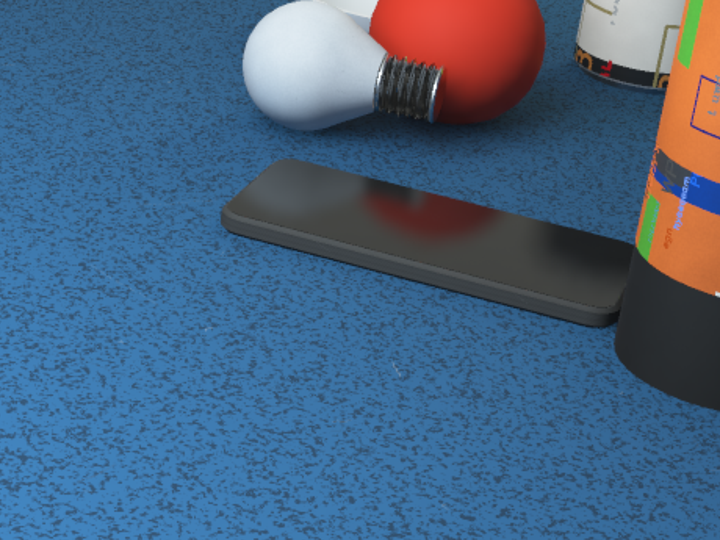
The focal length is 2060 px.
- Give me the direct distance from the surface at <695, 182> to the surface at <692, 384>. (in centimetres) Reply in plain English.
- My estimate is 7 centimeters.
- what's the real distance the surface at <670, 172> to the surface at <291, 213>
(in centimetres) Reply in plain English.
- They're about 16 centimeters apart.
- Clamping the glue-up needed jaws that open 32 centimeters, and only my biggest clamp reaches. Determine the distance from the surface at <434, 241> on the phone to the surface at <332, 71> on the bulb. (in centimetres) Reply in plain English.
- Roughly 12 centimeters.
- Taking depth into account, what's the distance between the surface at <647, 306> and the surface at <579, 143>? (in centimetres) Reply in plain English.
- 24 centimeters
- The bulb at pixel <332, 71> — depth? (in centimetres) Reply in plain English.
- Close to 86 centimeters.
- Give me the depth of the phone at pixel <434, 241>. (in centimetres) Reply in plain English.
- It's 77 centimeters away.
